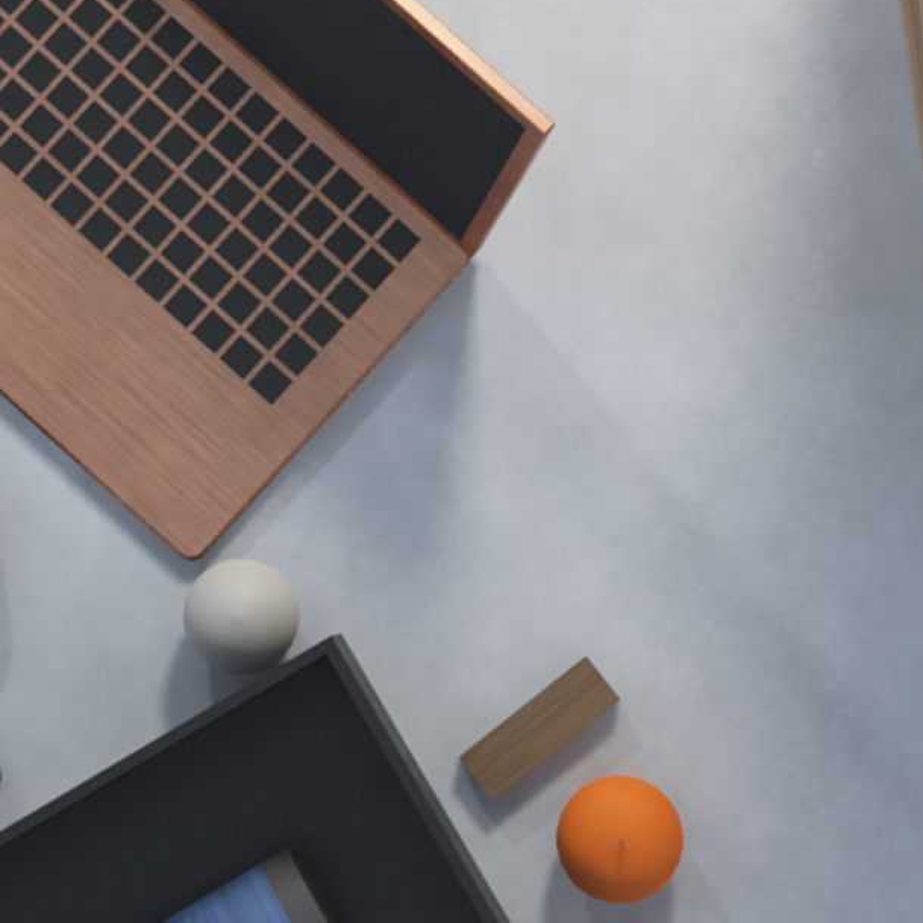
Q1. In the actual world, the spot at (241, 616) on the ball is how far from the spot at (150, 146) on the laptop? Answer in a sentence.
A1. The distance is about 0.24 m.

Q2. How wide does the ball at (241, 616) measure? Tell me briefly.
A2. Just about 0.05 m.

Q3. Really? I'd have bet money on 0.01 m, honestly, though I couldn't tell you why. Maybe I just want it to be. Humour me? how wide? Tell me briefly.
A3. Something like 0.05 m.

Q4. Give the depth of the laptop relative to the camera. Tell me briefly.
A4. Looks like 1.81 m.

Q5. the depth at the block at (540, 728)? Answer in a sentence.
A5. That's 1.79 m.

